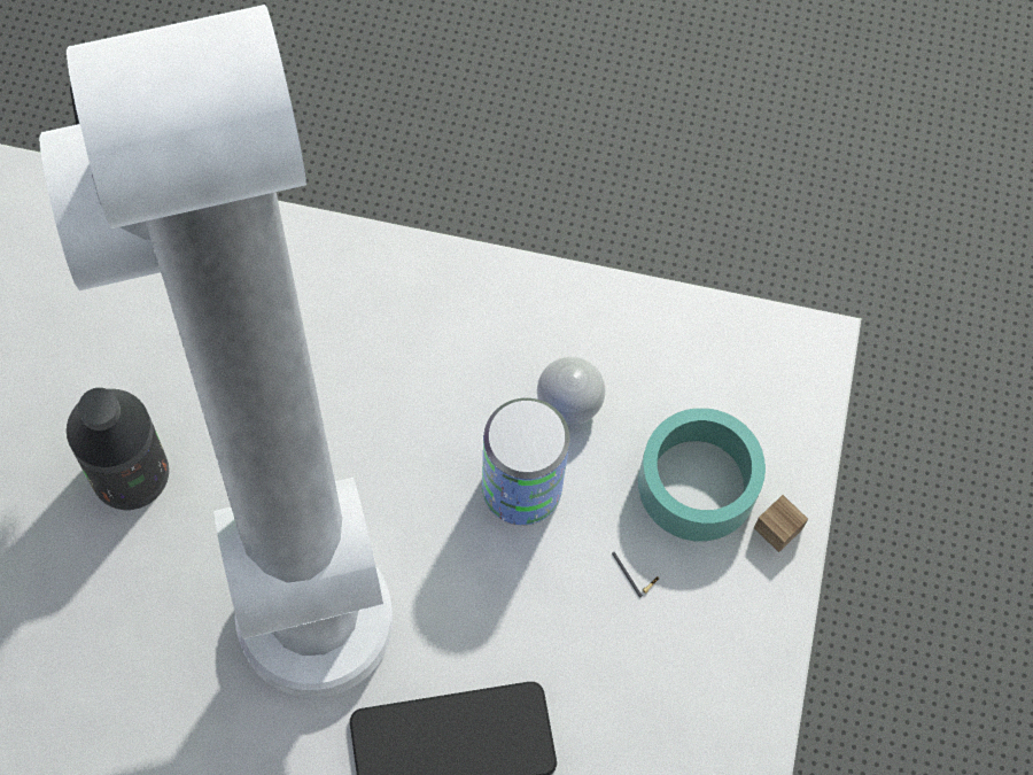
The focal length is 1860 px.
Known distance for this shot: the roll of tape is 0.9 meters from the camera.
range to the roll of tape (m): 0.9
